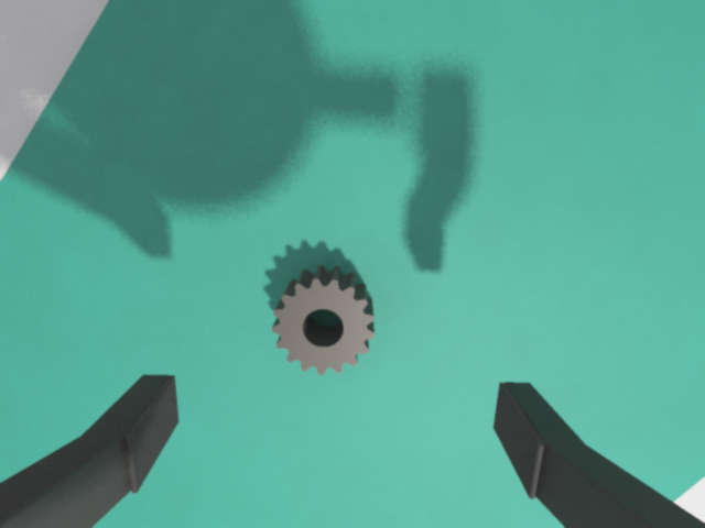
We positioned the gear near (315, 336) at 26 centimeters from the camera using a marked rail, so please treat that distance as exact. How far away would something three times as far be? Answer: 78 centimeters
